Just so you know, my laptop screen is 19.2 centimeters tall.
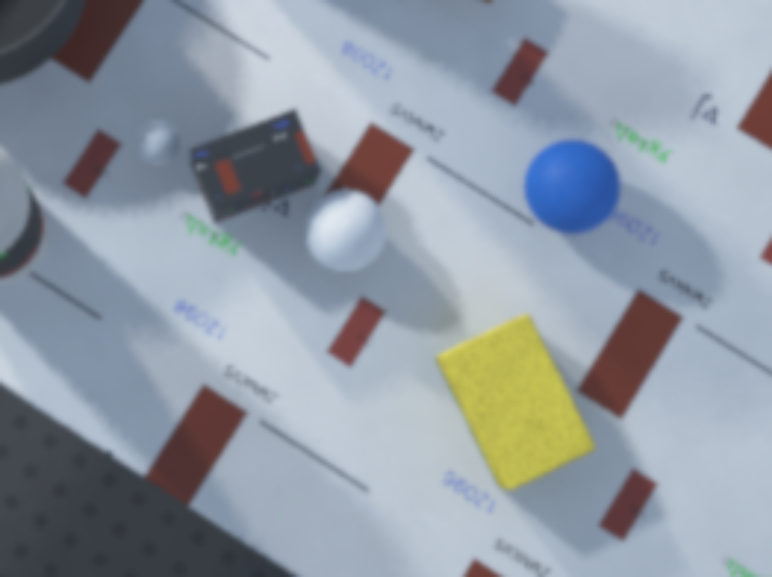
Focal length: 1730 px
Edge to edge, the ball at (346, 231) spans 5.3 centimeters.
